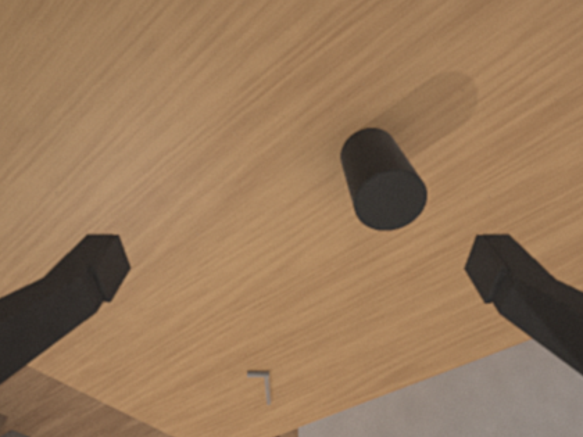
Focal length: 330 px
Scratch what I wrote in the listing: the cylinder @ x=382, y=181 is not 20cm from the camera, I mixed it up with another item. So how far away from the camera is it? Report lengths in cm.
17.8 cm
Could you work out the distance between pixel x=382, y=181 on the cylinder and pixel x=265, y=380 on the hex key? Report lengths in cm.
31.2 cm
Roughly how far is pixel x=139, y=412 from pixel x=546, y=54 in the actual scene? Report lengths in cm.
56.3 cm
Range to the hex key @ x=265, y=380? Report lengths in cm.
39.6 cm
